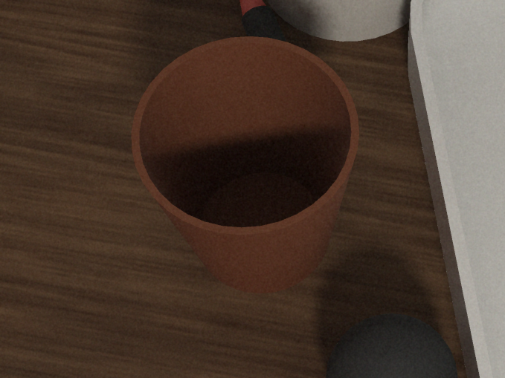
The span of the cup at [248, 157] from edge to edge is 8.4cm.
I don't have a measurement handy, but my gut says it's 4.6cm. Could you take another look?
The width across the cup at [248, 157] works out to 8.4cm.
